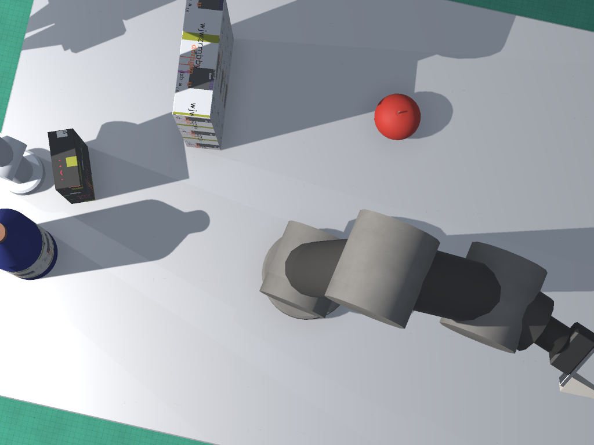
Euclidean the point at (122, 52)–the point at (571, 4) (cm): 131
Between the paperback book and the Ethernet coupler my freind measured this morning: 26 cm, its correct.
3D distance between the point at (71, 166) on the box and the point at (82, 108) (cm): 21
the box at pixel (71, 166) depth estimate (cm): 255
